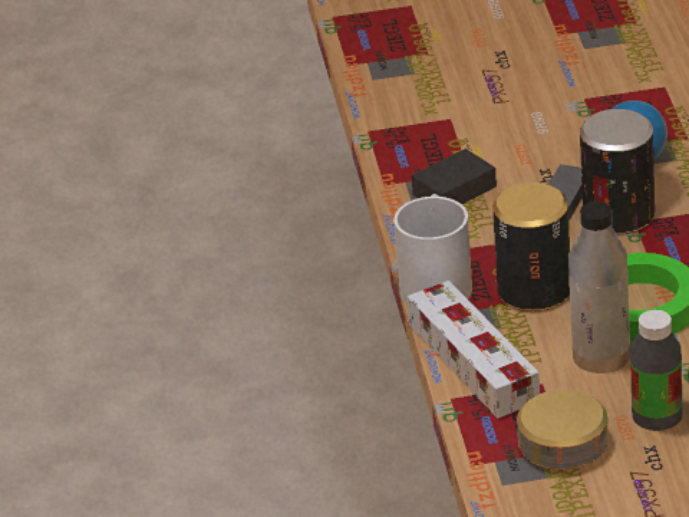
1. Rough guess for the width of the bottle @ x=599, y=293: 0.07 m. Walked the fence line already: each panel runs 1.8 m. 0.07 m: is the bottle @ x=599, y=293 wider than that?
no
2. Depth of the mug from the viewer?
It's roughly 3.41 m from the lens.
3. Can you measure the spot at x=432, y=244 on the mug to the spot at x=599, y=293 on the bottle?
Around 0.19 m.
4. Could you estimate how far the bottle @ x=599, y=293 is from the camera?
It's about 3.31 m away.
